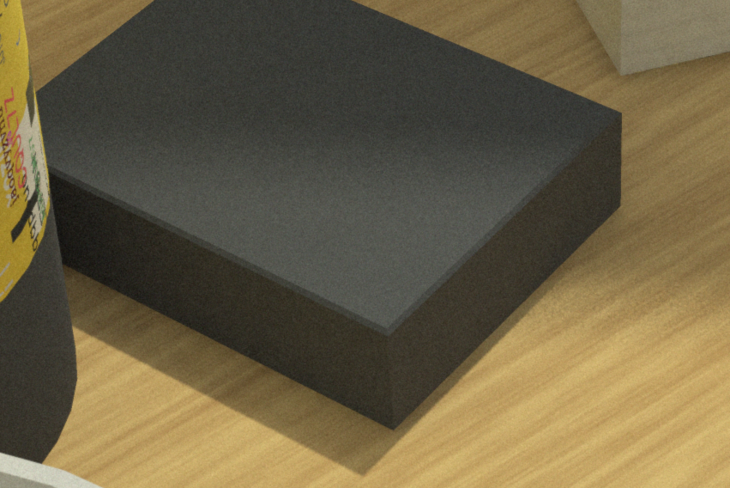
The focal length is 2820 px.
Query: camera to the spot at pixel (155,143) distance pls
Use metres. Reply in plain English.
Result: 0.502 m from the camera.
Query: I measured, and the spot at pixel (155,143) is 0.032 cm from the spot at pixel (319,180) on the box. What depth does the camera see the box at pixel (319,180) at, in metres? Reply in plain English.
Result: Around 0.492 m.
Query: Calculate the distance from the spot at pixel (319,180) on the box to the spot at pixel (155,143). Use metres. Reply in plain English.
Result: I think there's been a mix-up: it looks like 0.032 m, not 0.032 cm.
